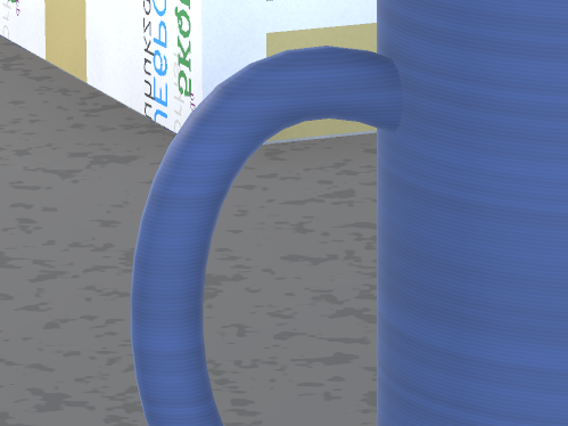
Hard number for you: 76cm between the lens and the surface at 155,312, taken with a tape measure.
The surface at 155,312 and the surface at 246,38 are 41.7cm apart.
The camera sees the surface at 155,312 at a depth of 76cm.
